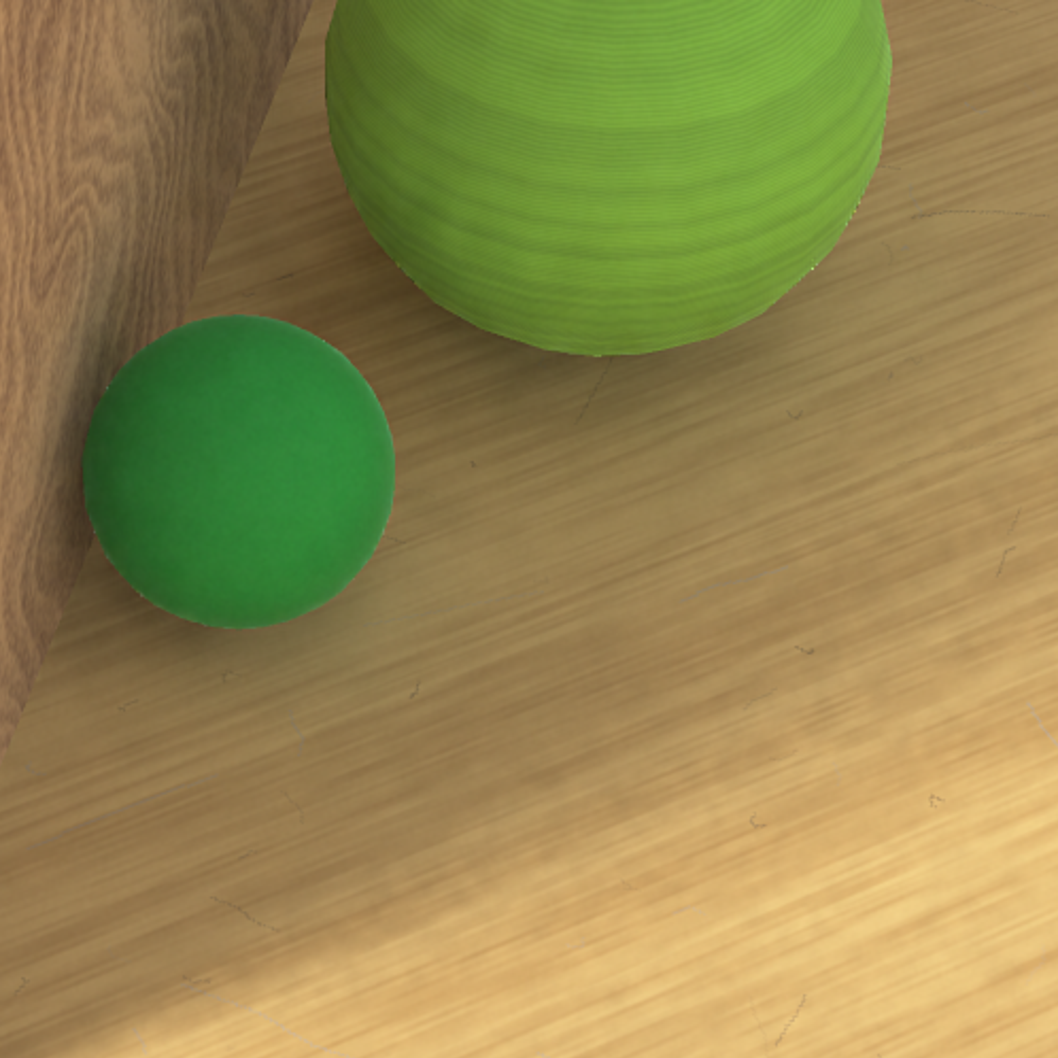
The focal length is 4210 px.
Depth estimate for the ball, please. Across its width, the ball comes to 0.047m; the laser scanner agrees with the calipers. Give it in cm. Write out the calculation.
Actual size ≈ 4.7 cm, as given
Edge pixels: (83, 471), (394, 471)
Size in the image = 394 − 83 = 311 px
Depth = focal length × actual size / size in the image = 4210 × 4.7 / 311 = 63.6 cm
